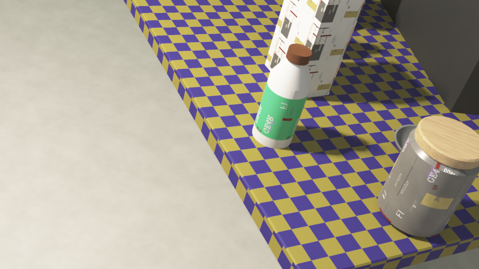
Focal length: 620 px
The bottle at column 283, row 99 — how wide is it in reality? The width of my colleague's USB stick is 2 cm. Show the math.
Distance from the camera ≈ 79.4 cm
Opposite edges: (265, 89), (305, 102)
Span in the image = √((305 − 265)² + (102 − 89)²) = 42 px
Real span = distance from the camera × span in the image / focal length = 79.4 × 42 / 620 = 5.4 cm
